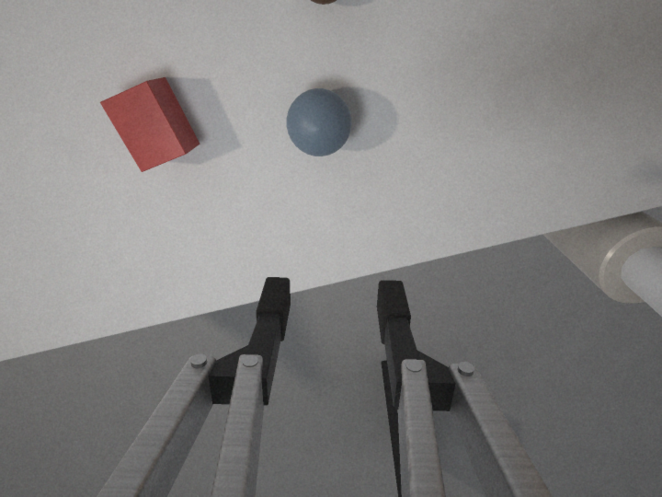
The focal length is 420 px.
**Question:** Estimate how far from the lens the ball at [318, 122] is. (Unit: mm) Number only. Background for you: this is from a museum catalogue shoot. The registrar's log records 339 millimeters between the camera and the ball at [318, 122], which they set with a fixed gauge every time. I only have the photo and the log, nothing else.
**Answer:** 339

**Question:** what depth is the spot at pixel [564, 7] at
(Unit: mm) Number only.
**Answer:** 349

